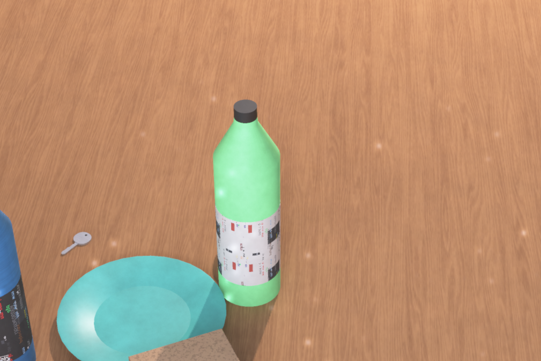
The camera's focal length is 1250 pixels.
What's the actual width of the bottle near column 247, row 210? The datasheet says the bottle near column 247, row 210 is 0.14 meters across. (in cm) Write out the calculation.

Physical size = 14.0 cm (as stated)
No estimate is needed, so the answer is 14.0 cm.
